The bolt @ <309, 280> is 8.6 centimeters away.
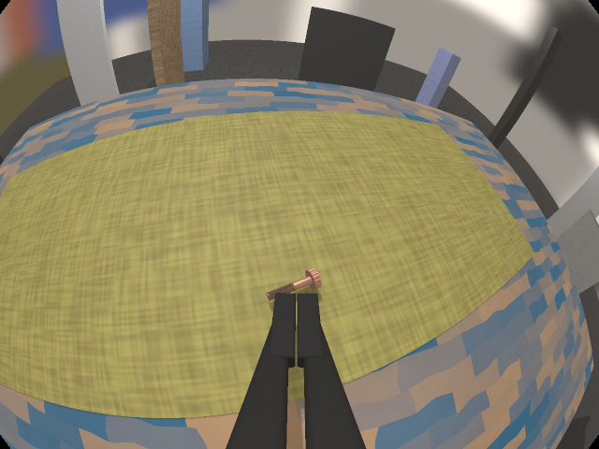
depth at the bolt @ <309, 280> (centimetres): 8.6
